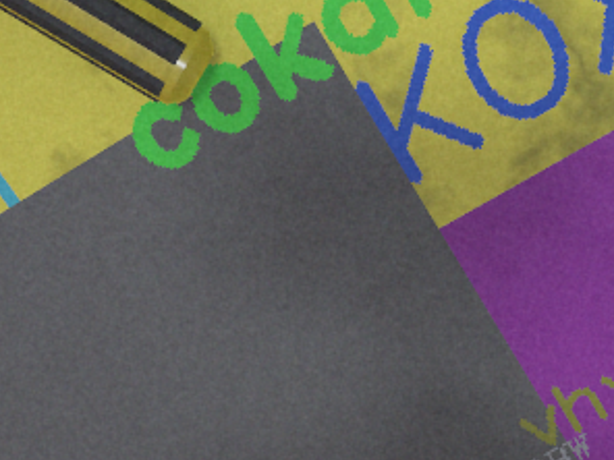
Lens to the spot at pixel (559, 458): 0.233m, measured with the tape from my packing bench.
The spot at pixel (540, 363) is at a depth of 0.227m.
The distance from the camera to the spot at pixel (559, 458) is 0.233m.
